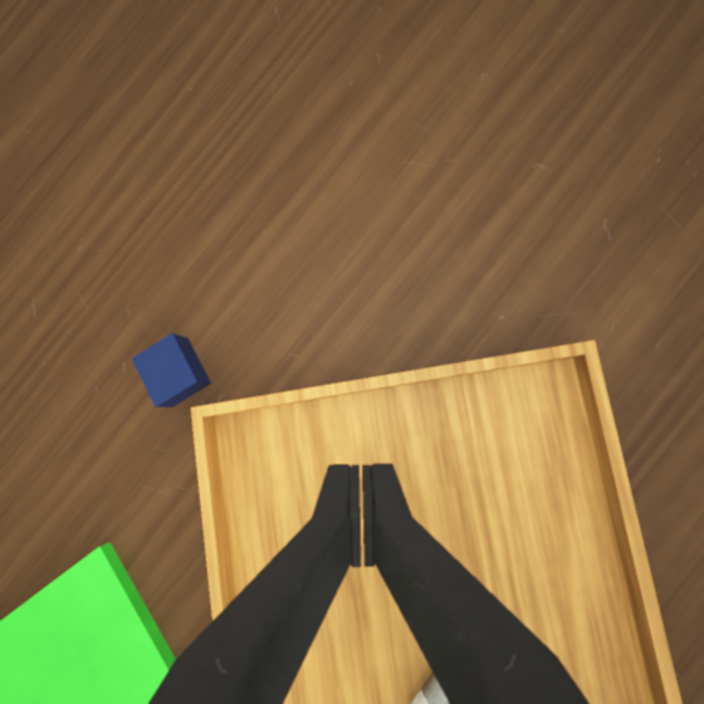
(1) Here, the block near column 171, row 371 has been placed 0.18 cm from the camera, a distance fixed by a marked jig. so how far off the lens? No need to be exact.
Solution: It looks closer to 25 cm, so I'd double-check that 0.18 cm.
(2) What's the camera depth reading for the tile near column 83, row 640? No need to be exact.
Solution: 24 cm.
